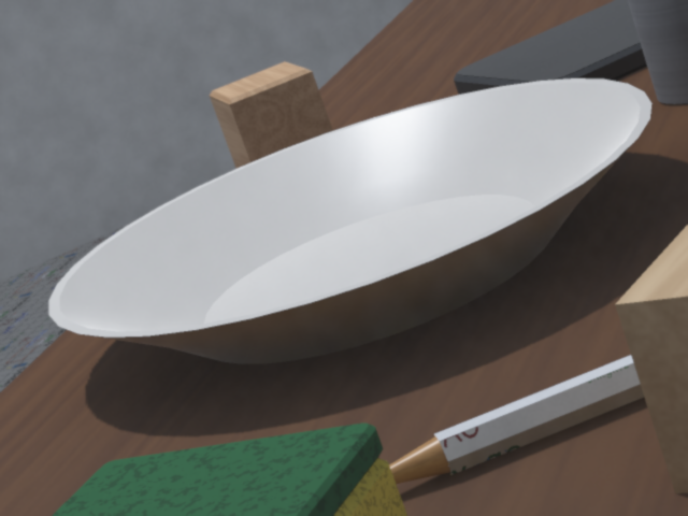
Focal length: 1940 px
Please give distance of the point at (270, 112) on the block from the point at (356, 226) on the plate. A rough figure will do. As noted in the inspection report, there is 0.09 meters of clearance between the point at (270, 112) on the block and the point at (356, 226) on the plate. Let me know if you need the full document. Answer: 0.09 meters.
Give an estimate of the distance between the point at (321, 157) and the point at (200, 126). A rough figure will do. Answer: 2.85 meters.
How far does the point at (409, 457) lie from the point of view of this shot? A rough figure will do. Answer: 0.29 meters.
